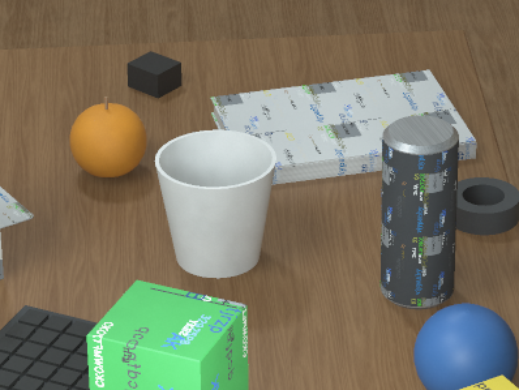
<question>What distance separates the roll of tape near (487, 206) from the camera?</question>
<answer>The distance between the lens and the roll of tape near (487, 206) is 6.2 feet.</answer>
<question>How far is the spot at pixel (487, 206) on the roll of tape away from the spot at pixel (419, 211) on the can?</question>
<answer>The distance from the spot at pixel (487, 206) on the roll of tape to the spot at pixel (419, 211) on the can is 0.5 feet.</answer>
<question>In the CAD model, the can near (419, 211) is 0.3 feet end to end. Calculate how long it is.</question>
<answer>The longest visible dimension of the can near (419, 211) is 0.3 feet.</answer>
